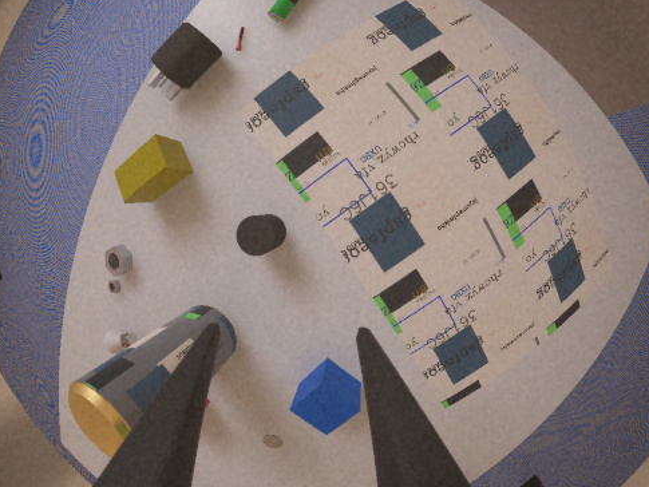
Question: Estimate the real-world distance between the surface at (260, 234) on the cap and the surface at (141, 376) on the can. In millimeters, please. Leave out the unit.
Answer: 107

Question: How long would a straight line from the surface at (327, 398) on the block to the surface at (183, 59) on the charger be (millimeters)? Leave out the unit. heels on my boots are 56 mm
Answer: 262

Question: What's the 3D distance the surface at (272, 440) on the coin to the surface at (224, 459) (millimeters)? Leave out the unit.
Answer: 84

